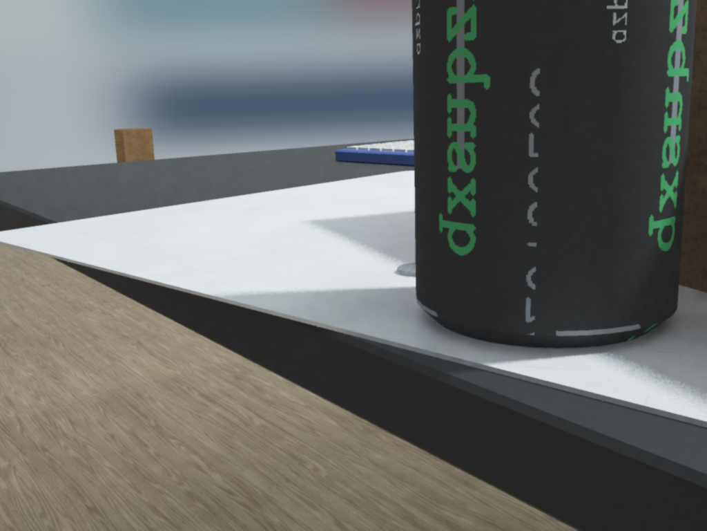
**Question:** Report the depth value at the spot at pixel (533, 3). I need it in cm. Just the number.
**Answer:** 22

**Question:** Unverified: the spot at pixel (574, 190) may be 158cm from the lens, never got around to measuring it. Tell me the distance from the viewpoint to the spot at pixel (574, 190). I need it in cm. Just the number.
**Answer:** 23

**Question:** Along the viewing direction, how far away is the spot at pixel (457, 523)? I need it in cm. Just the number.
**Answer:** 139

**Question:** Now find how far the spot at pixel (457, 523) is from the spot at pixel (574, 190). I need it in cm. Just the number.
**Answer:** 127

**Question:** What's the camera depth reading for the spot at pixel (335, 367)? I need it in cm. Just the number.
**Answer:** 27

